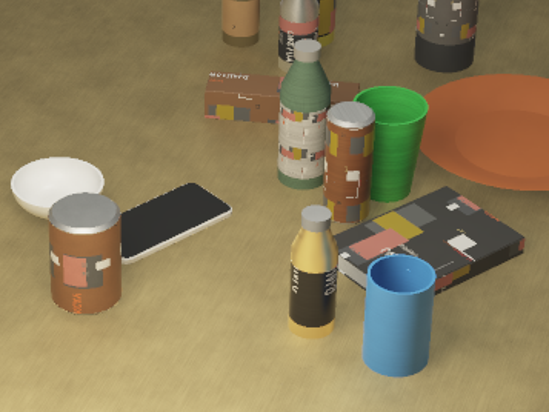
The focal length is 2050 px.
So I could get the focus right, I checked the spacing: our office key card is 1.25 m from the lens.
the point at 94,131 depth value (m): 2.44
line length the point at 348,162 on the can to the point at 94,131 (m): 0.36
